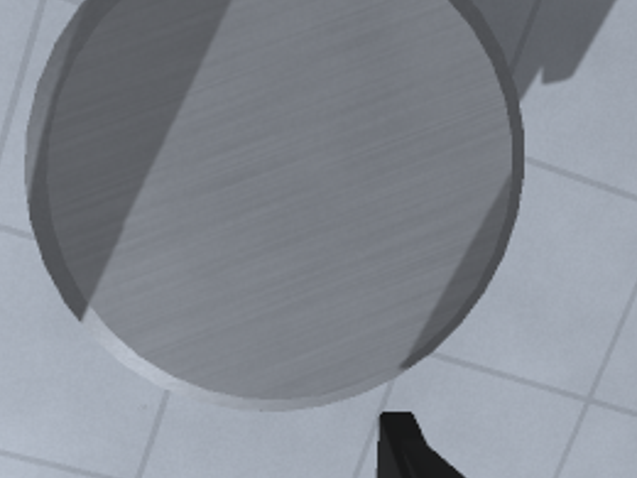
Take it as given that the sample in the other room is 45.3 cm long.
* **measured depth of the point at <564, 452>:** 20.1 cm
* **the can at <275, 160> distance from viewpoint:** 13.7 cm
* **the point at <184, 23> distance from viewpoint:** 12.9 cm
